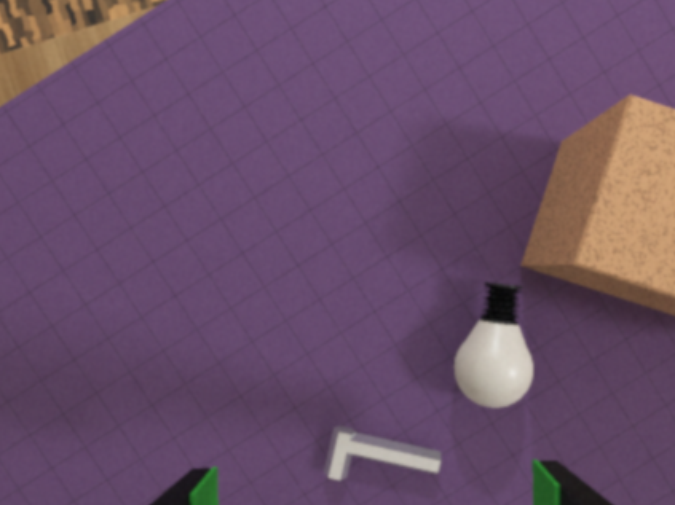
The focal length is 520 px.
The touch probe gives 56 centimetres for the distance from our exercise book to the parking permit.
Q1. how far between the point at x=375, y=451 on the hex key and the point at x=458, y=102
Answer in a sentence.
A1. Going straight from the point at x=375, y=451 on the hex key to the point at x=458, y=102 covers 13.6 centimetres.

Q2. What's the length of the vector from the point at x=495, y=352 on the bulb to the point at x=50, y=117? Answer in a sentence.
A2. In the real scene, the point at x=495, y=352 on the bulb and the point at x=50, y=117 are separated by 18.7 centimetres, point to point.

